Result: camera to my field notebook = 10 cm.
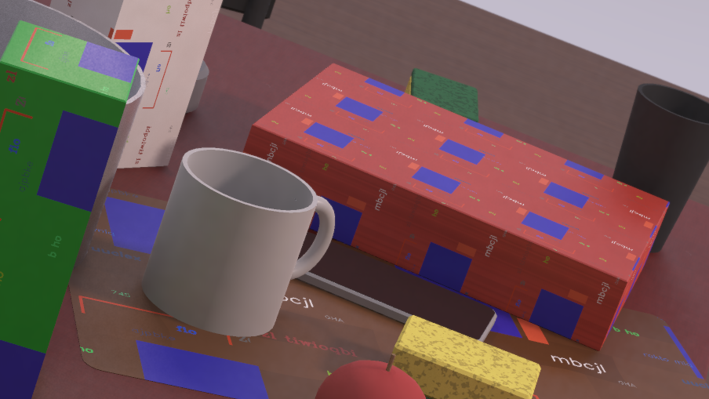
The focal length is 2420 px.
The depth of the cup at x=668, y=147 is 182 cm.
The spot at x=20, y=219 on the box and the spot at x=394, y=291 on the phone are 41 cm apart.
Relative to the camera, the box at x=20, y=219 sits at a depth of 124 cm.
